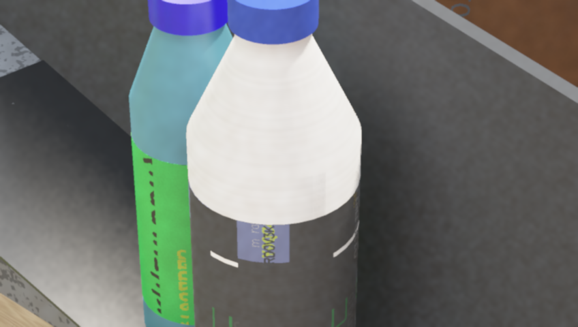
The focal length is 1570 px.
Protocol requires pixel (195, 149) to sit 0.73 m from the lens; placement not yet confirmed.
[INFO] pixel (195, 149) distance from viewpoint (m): 0.532
